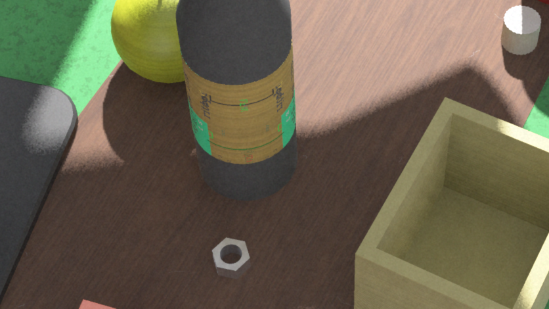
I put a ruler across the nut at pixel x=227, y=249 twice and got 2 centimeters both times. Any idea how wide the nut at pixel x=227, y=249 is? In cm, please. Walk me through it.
True size: about 2.0 cm (given)
Answer: 2.0 cm
